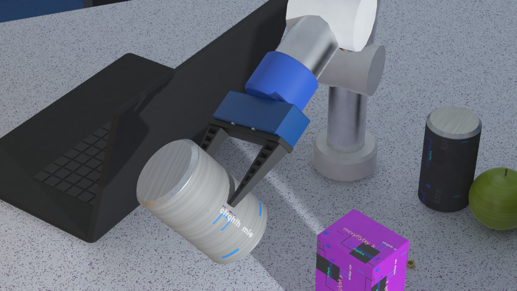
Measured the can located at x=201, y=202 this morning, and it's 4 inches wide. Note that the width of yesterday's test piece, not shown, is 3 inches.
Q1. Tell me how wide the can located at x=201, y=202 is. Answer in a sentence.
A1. The physical width of the can located at x=201, y=202 comes out to 4 inches.

